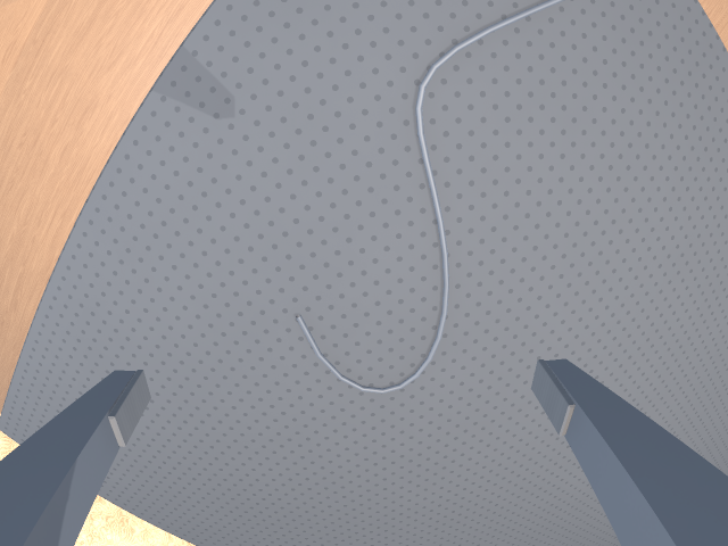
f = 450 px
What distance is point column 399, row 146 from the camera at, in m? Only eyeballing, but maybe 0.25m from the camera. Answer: 0.259m
